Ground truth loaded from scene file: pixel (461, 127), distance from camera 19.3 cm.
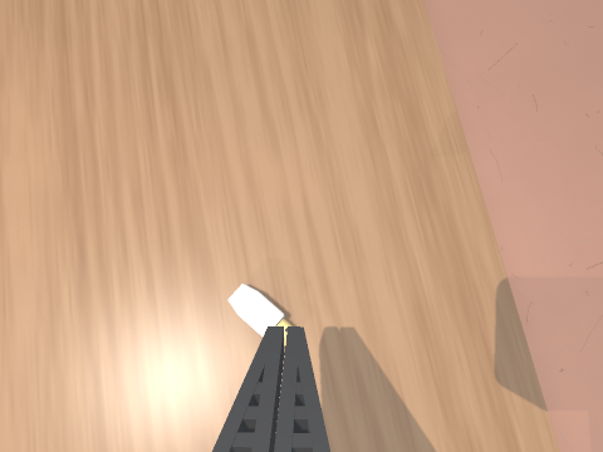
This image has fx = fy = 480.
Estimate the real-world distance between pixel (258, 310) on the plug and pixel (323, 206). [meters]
It comes to 0.047 m.

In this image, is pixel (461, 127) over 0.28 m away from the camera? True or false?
false

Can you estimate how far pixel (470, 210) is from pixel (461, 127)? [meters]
0.035 m

